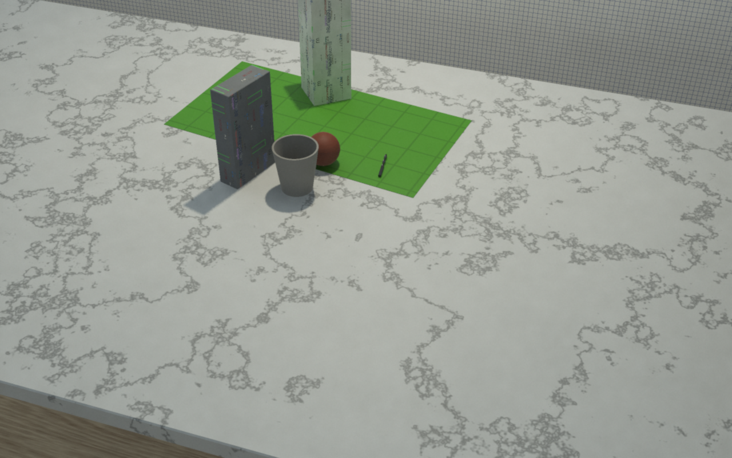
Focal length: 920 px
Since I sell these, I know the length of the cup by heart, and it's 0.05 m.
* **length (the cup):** 0.05 m
